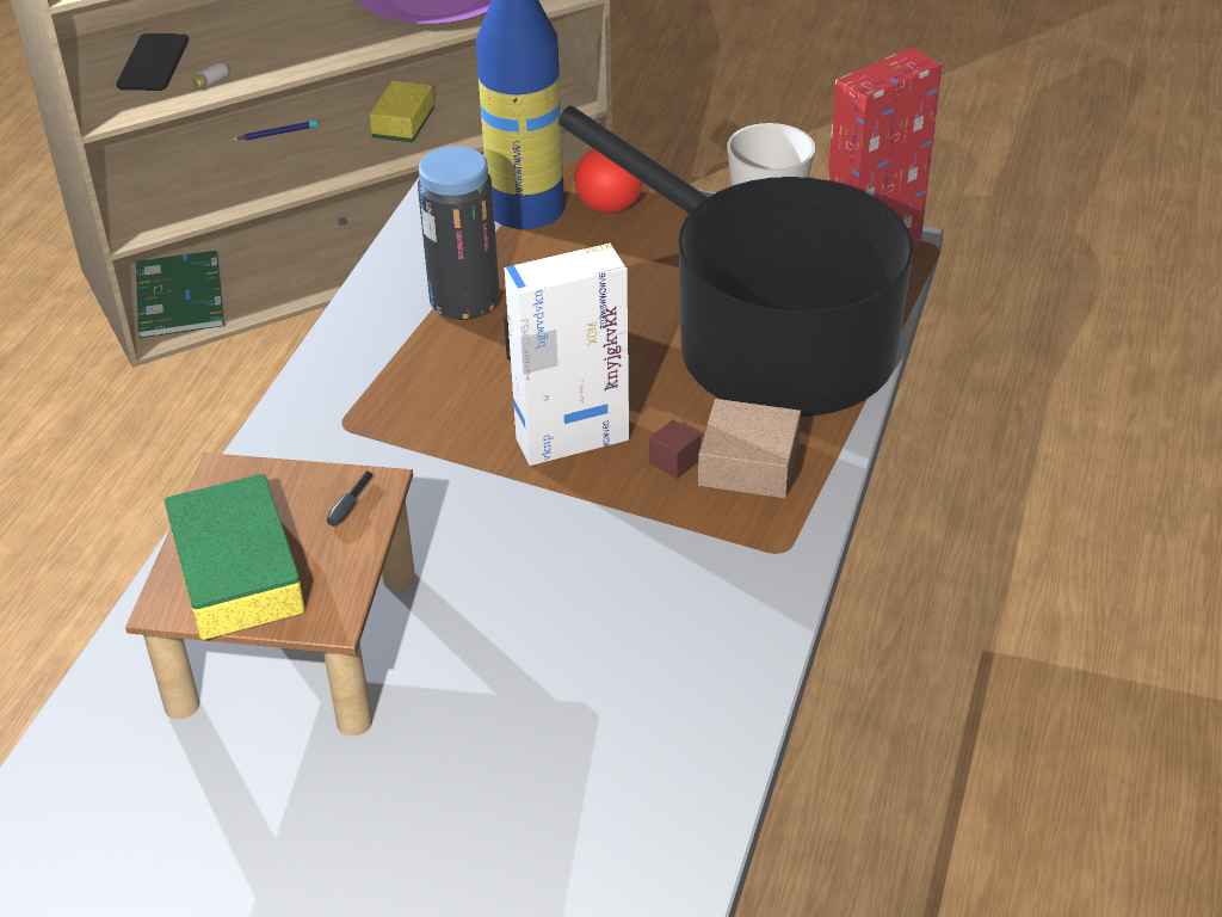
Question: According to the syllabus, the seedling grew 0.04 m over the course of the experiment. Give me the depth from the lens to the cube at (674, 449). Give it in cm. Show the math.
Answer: Physical span ≈ 4.4 cm
Edges: (652, 436), (696, 461)
Apparent span = √((696 − 652)² + (461 − 436)²) = 51 px
Focal length ≈ 1800 px
Distance = focal length × physical span / apparent span = 1800 × 4.4 / 51 = 155.3 cm
